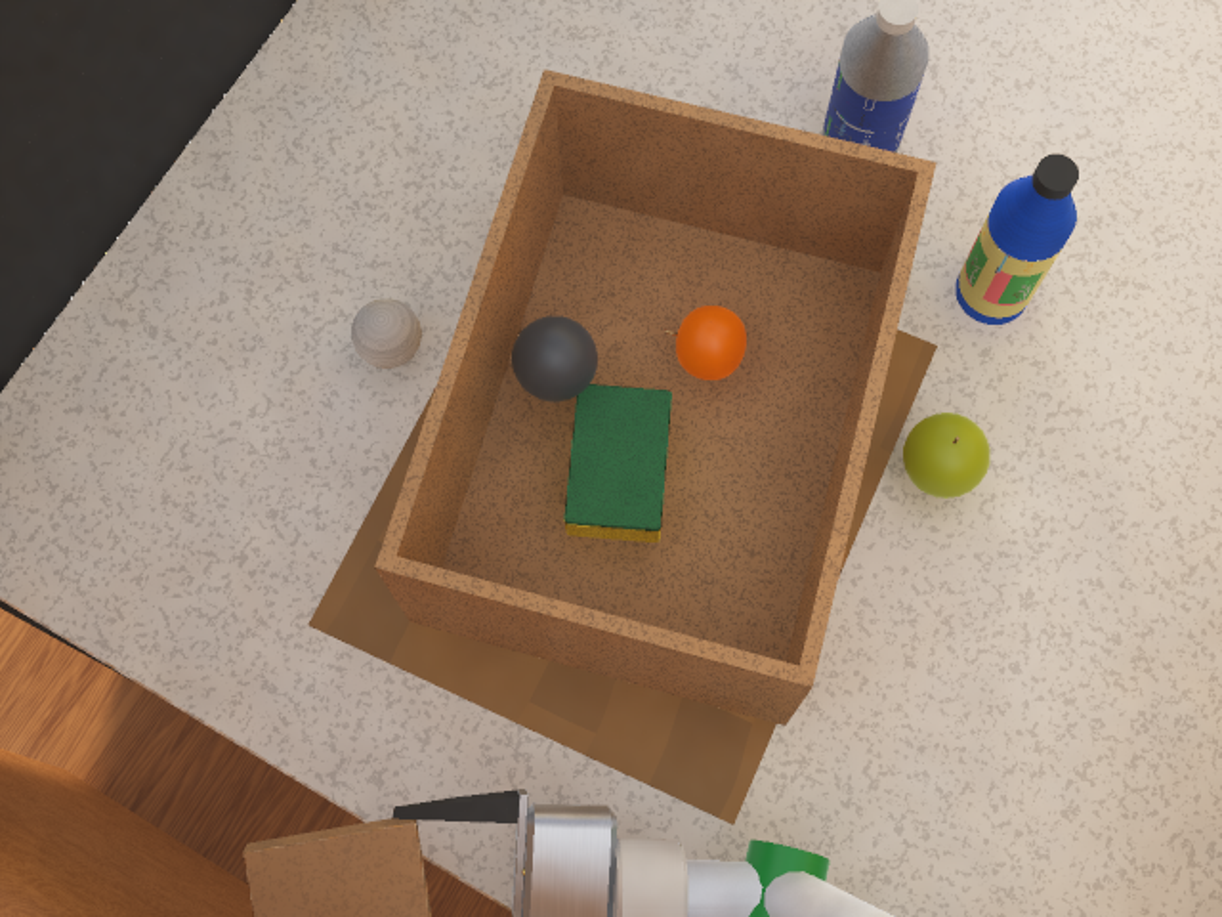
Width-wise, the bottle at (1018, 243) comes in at 6 cm.
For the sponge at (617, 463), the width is 7 cm.
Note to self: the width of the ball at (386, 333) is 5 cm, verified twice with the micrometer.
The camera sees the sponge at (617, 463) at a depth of 105 cm.
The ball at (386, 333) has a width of 5 cm.
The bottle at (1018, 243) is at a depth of 100 cm.
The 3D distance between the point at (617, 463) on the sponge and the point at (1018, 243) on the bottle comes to 32 cm.
